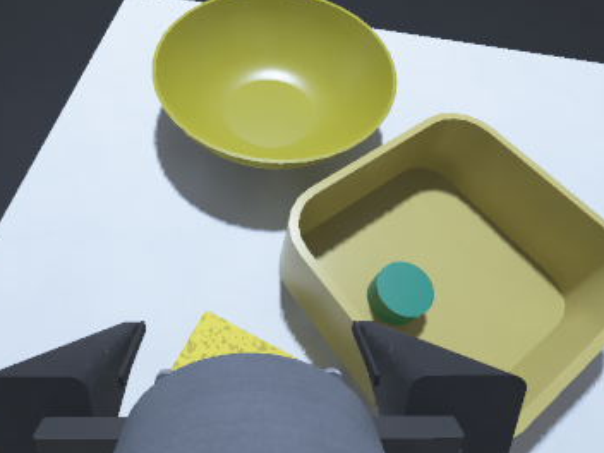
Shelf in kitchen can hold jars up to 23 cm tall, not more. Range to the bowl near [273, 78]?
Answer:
37.7 cm
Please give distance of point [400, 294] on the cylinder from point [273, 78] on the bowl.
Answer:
23 cm
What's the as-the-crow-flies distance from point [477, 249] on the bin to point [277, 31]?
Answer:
25.7 cm
